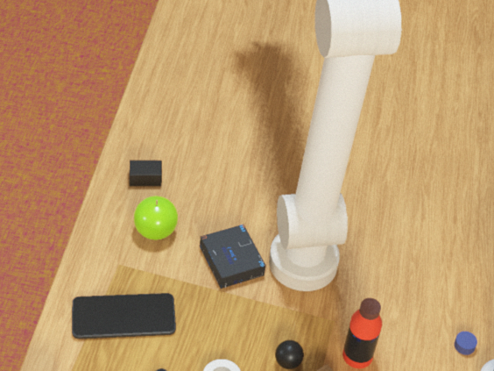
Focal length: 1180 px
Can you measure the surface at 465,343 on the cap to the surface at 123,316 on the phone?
They're about 0.52 m apart.
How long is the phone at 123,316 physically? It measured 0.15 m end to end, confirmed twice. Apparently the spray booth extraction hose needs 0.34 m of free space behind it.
0.15 m end to end.
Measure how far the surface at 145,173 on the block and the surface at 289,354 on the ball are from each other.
It comes to 0.41 m.
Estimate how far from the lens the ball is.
The camera is 1.7 m from the ball.
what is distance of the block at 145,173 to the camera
It's 1.93 m away.
